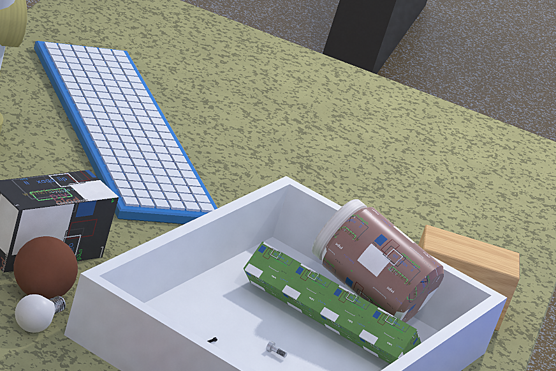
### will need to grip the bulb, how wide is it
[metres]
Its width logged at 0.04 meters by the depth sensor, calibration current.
0.04 meters

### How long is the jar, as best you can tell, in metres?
0.13 meters

